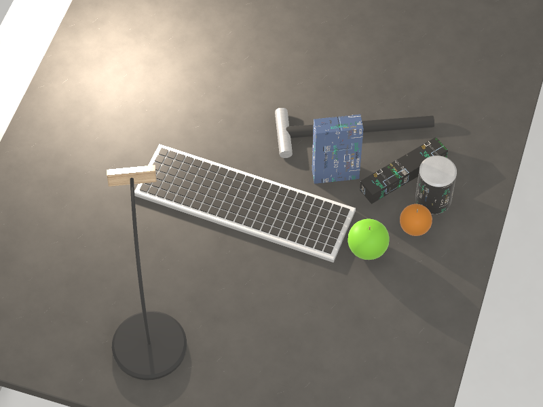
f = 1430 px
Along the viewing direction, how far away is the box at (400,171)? I'd say 2.91 metres.
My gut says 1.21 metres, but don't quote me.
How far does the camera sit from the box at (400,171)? Around 2.91 metres.
